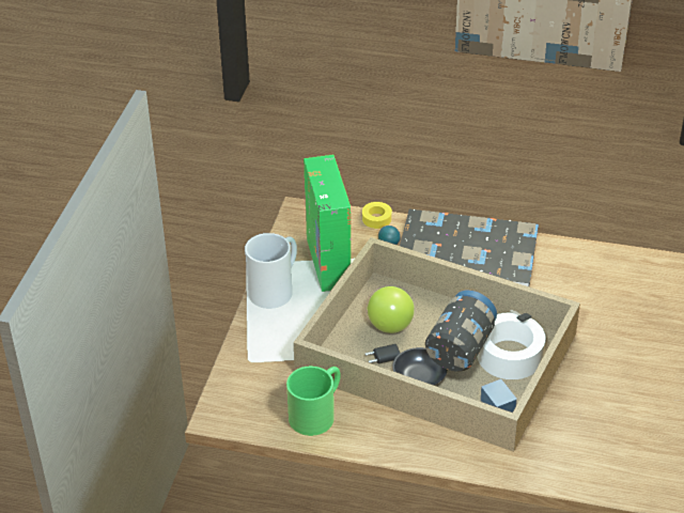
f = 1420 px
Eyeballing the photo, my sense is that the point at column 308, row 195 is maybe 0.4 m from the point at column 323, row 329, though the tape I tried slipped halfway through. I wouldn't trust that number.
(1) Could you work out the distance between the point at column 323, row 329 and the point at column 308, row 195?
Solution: around 0.3 m
